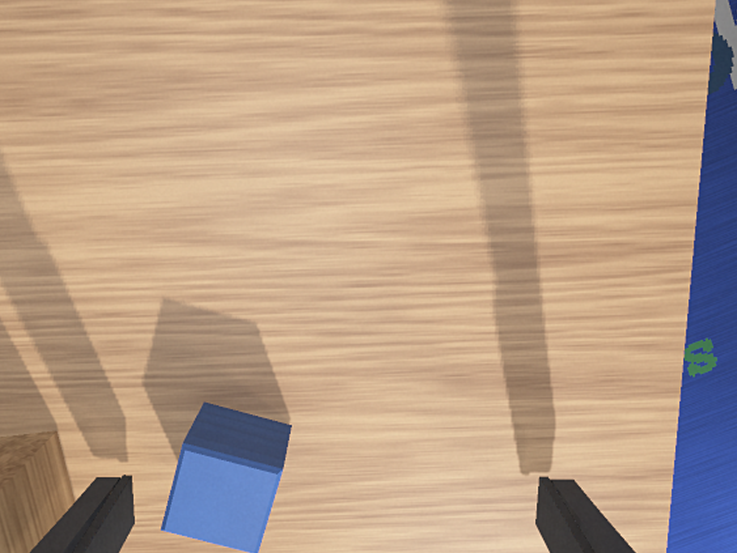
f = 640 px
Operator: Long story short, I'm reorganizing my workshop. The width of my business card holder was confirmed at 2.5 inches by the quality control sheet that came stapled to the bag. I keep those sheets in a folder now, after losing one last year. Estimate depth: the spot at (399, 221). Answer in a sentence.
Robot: The depth of the spot at (399, 221) is 5.9 inches.
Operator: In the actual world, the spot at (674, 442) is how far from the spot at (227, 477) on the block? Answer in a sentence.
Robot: As the crow flies, the spot at (227, 477) on the block to the spot at (674, 442) is 4.4 inches.
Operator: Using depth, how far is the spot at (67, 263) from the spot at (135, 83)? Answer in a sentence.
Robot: Going straight from the spot at (67, 263) to the spot at (135, 83) covers 1.8 inches.
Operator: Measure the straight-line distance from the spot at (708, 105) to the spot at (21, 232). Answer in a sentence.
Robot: The 3D distance between the spot at (708, 105) and the spot at (21, 232) comes to 6.3 inches.
